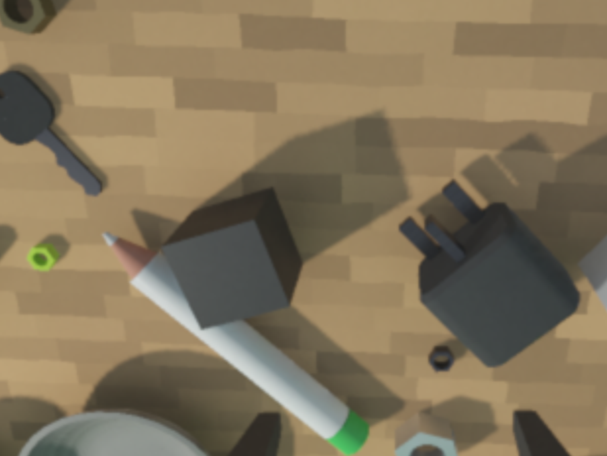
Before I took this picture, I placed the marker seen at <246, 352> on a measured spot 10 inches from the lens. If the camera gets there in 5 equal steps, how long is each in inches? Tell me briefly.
It works out to 2 inches.
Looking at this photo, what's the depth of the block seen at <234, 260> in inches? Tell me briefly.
The camera is 8.5 inches from the block seen at <234, 260>.
